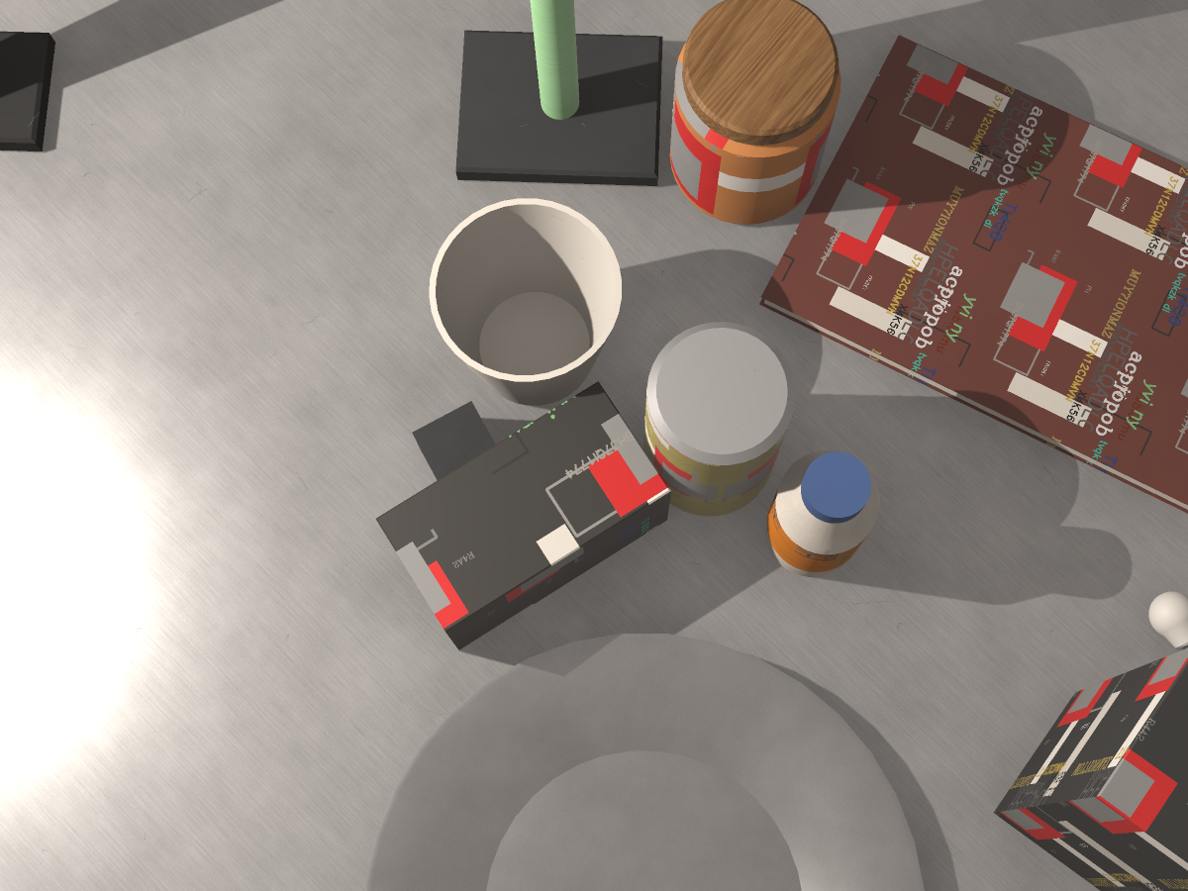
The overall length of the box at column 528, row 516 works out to 122 millimetres.
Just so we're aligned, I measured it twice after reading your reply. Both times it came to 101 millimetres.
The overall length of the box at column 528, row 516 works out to 101 millimetres.
